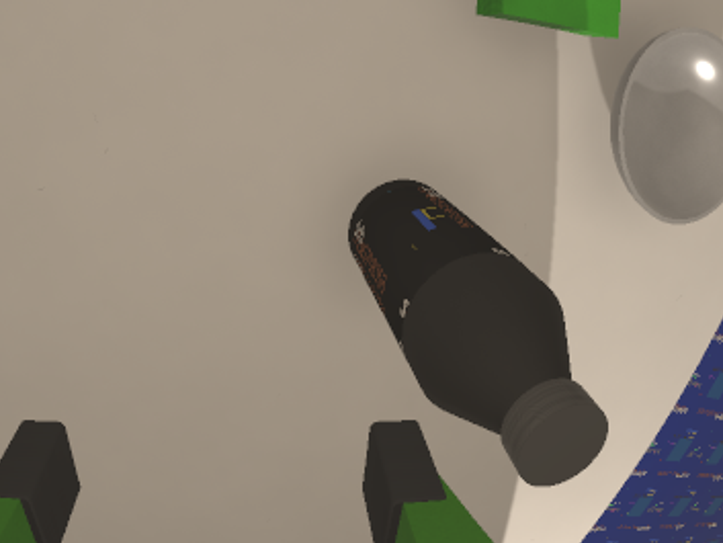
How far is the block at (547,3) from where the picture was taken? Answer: 0.246 meters
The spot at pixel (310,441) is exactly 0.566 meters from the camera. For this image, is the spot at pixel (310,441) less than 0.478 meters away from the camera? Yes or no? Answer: no
